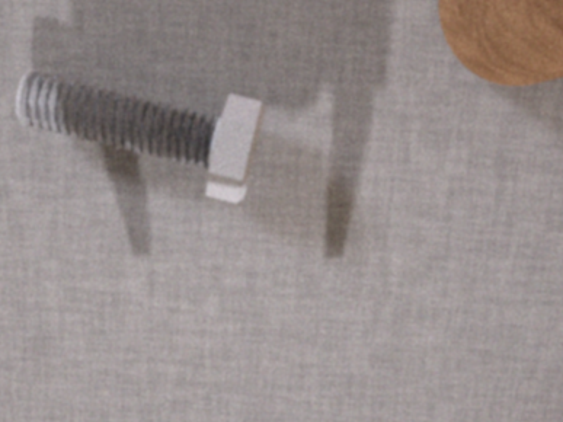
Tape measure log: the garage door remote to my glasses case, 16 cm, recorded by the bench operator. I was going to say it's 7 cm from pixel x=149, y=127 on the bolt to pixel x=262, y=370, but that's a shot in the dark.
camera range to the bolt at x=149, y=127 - 15 cm
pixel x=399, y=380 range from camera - 18 cm
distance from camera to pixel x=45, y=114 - 15 cm
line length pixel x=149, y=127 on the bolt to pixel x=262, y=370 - 8 cm
